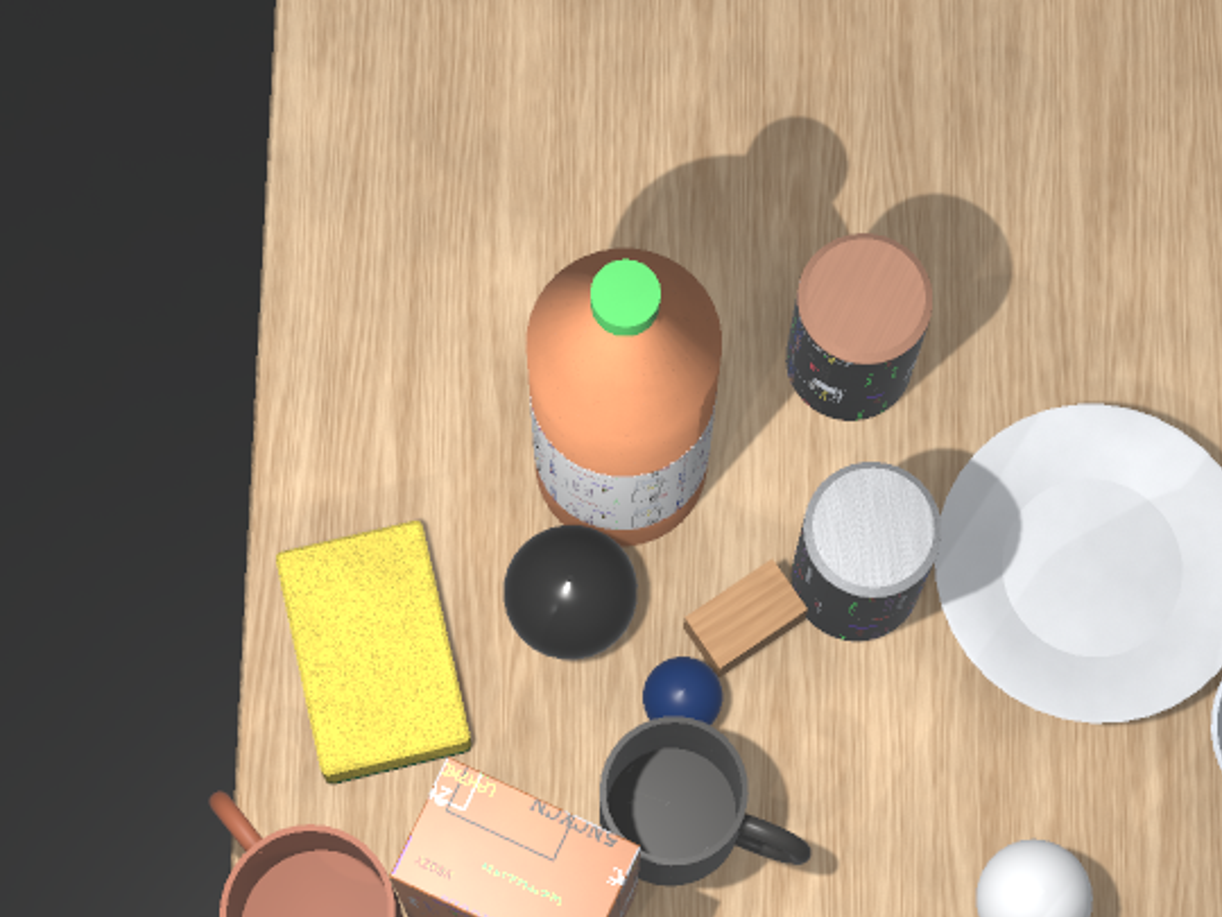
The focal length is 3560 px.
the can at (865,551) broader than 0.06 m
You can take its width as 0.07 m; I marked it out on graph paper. yes
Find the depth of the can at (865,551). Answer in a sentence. Seen from the camera, the can at (865,551) lies at a depth of 1.87 m.
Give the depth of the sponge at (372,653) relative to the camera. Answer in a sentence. The distance from the camera to the sponge at (372,653) is 1.93 m.
